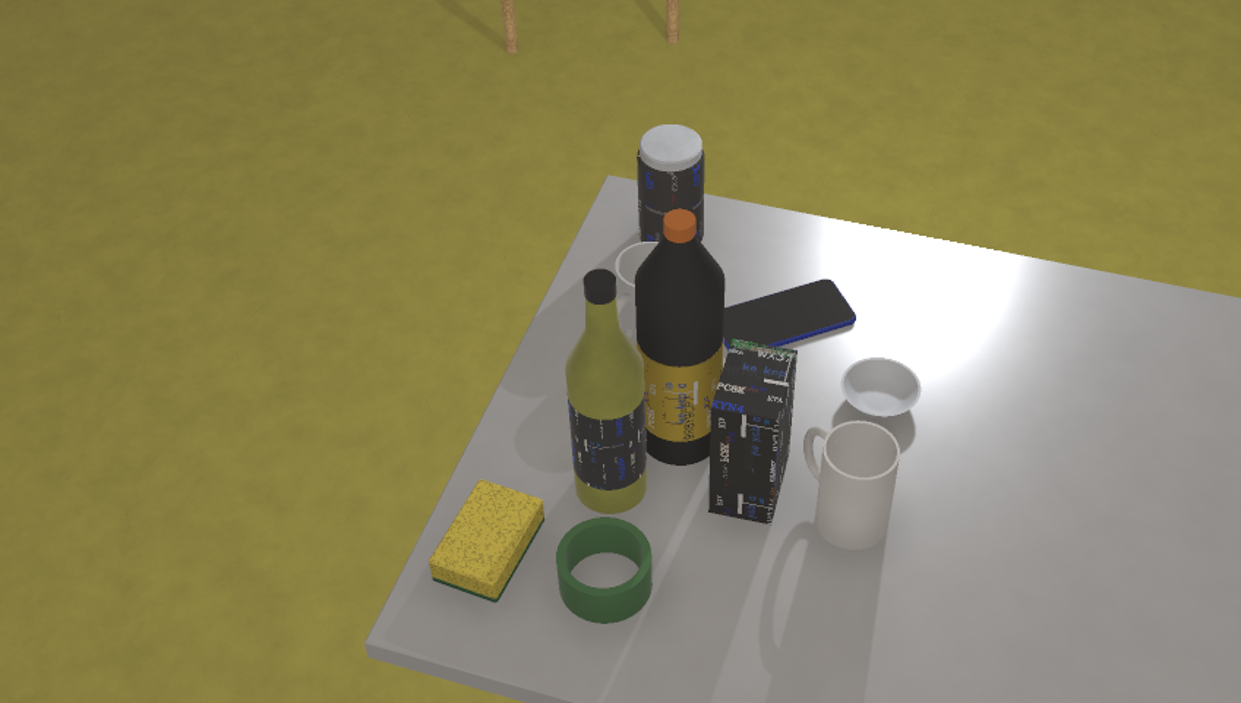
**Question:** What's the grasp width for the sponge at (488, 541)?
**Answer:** Around 0.08 meters.

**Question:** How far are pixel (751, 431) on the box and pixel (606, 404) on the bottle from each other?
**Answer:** Around 0.14 meters.

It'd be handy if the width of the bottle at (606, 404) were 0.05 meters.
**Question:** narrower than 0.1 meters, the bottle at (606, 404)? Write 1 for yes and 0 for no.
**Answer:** 1

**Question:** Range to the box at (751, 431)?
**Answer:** Around 1.44 meters.

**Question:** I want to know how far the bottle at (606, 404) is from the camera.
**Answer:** Around 1.43 meters.

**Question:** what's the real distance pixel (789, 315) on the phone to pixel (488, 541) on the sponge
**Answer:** Around 0.47 meters.

